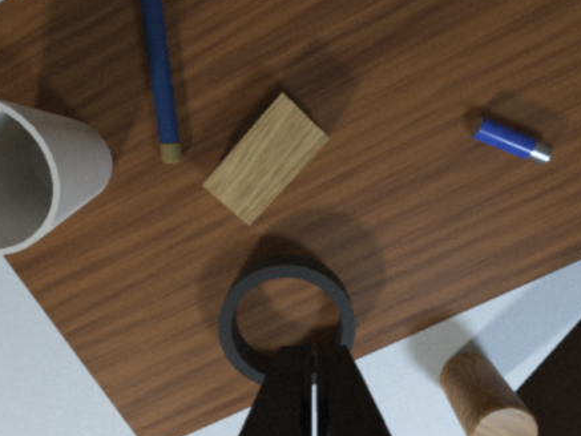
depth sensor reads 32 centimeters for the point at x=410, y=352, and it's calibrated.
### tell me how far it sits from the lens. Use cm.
32 centimeters

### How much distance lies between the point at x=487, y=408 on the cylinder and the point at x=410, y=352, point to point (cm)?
around 7.1 centimeters

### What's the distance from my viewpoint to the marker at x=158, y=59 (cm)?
around 26.9 centimeters

